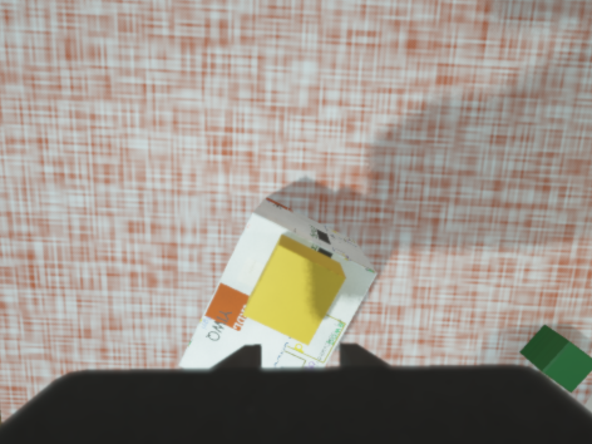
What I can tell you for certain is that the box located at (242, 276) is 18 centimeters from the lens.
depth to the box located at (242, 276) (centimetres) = 18
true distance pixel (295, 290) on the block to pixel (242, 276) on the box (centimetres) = 3.5
